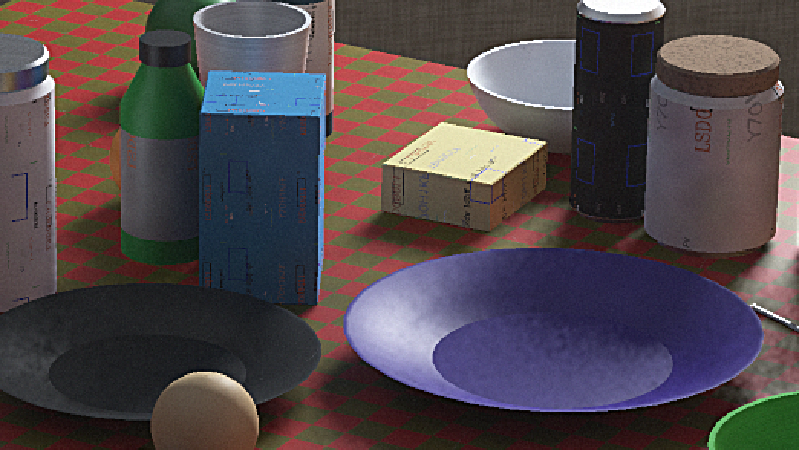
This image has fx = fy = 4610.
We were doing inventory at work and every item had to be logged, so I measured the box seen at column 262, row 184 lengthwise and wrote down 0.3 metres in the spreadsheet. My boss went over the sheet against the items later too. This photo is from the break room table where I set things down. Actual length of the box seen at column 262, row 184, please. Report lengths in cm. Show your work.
Actual size = 30.0 cm (given)
So the length is 30.0 cm.
